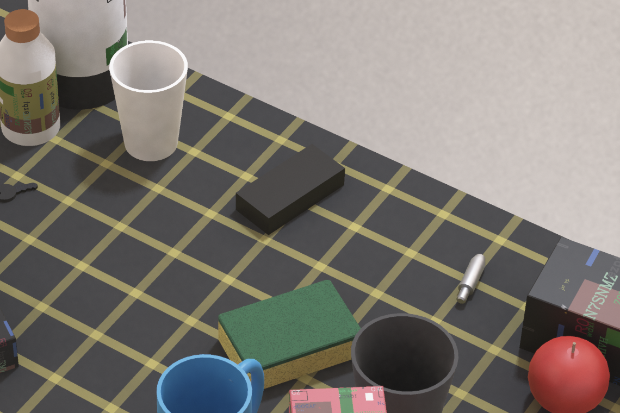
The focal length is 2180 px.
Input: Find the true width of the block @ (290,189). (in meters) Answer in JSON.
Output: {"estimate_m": 0.05}
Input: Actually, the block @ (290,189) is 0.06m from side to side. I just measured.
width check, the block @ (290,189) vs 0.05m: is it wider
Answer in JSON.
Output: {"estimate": true}
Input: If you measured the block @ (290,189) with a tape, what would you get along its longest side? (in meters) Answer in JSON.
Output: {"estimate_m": 0.12}
